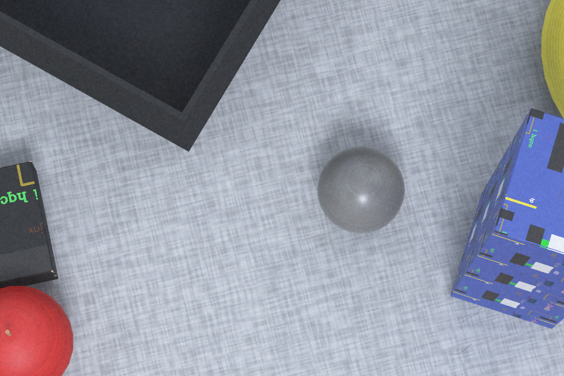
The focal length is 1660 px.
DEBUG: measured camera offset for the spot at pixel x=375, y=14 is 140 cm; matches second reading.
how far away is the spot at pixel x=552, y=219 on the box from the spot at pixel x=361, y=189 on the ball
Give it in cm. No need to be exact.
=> 22 cm
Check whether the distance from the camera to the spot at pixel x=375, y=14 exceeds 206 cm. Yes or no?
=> no
